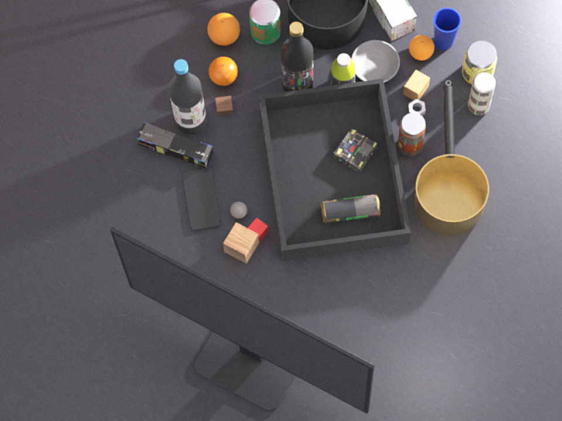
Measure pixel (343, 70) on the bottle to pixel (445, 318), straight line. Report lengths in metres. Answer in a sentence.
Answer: Measured in 3D, the distance from pixel (343, 70) on the bottle to pixel (445, 318) is 0.64 metres.
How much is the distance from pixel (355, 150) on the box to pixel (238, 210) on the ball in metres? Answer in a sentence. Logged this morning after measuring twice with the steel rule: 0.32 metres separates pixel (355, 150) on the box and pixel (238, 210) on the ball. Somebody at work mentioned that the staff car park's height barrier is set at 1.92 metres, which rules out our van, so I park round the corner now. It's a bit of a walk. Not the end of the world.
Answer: In the real scene, pixel (355, 150) on the box and pixel (238, 210) on the ball are separated by 0.32 metres, point to point.
